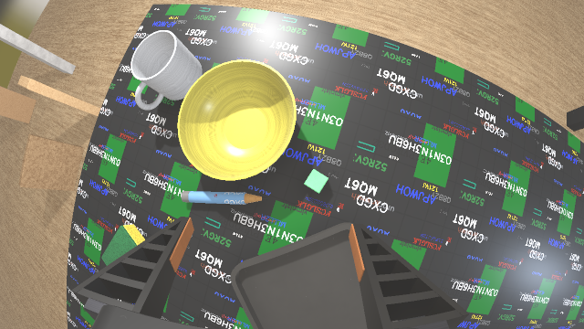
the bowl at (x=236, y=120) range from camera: 38 cm
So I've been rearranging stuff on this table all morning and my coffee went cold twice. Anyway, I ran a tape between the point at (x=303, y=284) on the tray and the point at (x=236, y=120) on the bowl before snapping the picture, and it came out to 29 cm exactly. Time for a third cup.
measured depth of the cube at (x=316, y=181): 37 cm
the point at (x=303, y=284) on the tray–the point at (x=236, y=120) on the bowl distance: 29 cm
